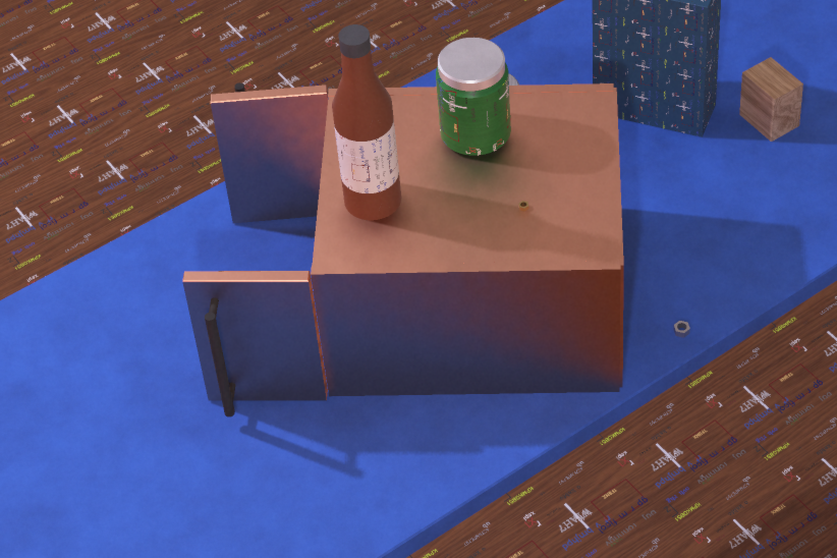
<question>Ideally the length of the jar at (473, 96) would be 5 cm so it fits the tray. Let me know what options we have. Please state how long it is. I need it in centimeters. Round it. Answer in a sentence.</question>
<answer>I'd say 12 cm.</answer>
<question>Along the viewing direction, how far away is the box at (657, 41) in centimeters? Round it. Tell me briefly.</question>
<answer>Looks like 245 cm.</answer>
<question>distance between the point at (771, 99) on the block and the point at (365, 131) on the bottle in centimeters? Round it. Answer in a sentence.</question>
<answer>I'd say 60 cm.</answer>
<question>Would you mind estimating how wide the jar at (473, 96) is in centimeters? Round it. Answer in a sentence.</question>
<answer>That'd be about 7 cm.</answer>
